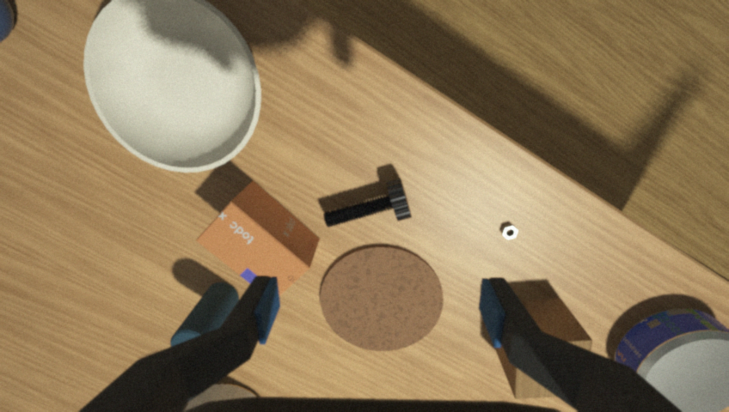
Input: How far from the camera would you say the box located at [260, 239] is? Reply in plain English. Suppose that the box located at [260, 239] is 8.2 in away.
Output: That's 8.2 in.
